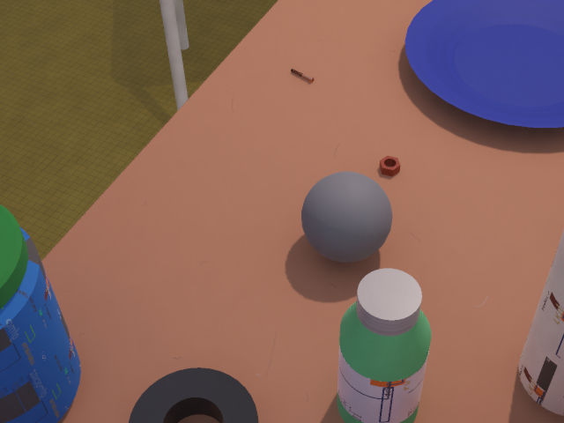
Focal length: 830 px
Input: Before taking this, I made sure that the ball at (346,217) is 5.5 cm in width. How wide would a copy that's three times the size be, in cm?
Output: 16.5 cm
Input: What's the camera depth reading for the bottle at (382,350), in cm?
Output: ~39.2 cm
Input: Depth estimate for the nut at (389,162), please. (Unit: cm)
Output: ~58.7 cm
